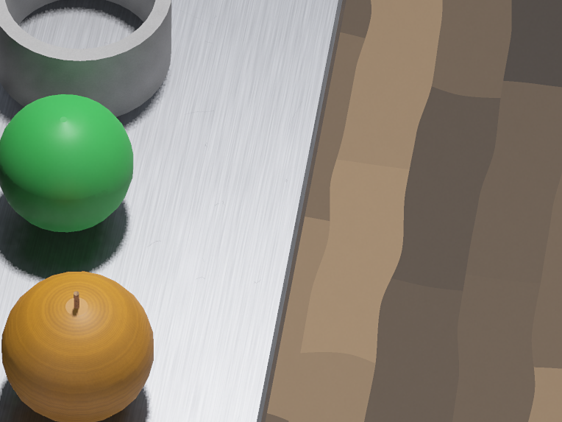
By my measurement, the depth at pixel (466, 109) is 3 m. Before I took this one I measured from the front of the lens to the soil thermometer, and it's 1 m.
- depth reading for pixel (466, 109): 3 m
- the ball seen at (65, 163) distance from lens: 1.9 m
